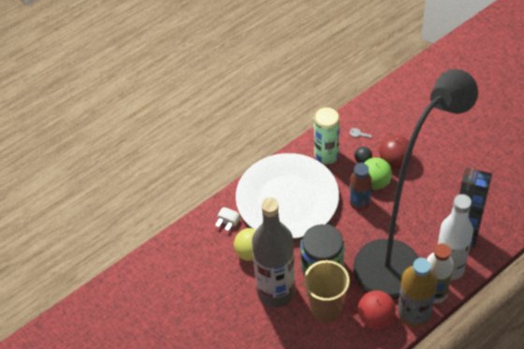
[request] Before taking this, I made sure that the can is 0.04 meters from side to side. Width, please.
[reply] 0.04 meters
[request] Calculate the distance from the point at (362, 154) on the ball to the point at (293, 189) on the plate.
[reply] About 0.13 meters
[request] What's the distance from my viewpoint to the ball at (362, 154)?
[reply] About 1.63 meters
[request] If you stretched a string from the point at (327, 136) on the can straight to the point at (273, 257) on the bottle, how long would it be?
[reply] About 0.29 meters
